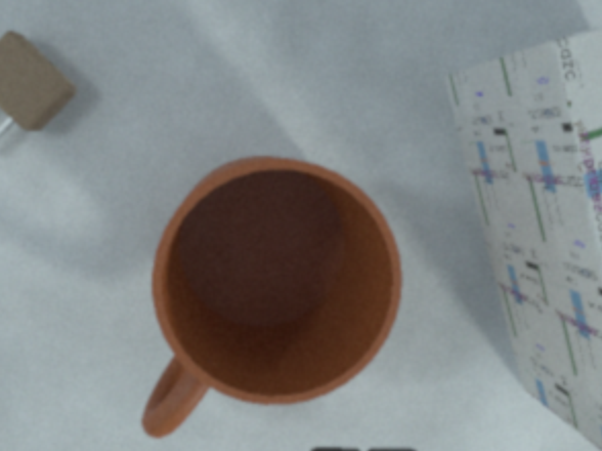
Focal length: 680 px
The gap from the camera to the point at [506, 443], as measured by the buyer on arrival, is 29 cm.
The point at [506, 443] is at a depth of 29 cm.
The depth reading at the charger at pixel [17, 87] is 24 cm.
